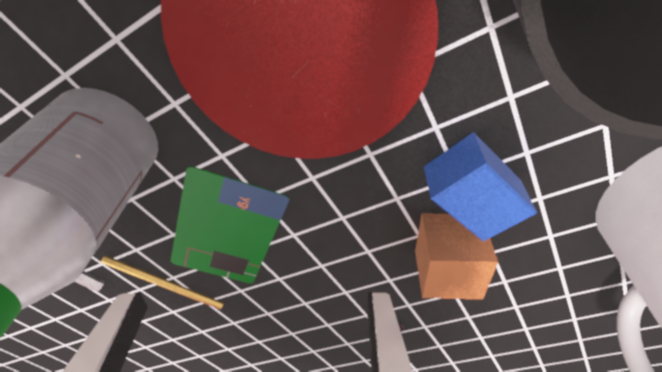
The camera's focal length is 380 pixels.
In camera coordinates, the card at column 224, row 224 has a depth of 9 inches.
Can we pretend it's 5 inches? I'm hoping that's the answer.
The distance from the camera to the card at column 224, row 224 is 9 inches.
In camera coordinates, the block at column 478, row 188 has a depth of 6 inches.
